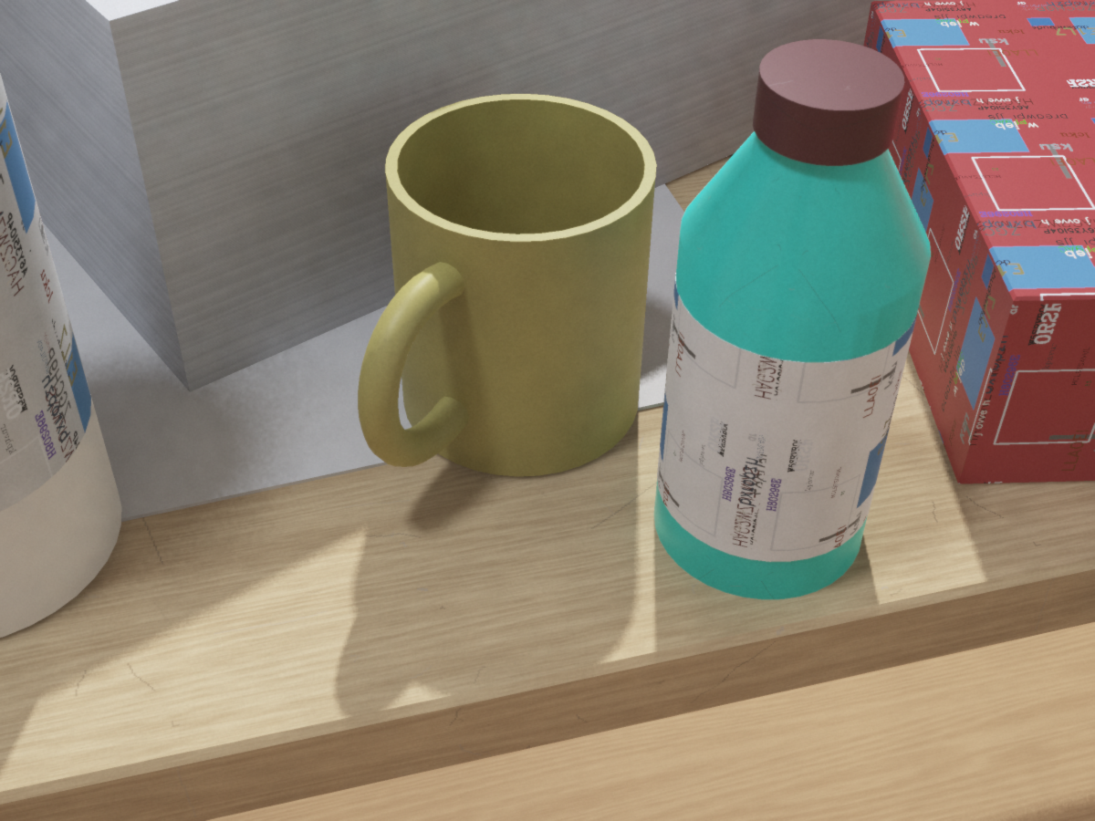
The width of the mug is 68mm.
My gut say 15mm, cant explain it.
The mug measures 68mm across.
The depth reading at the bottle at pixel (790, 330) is 300mm.
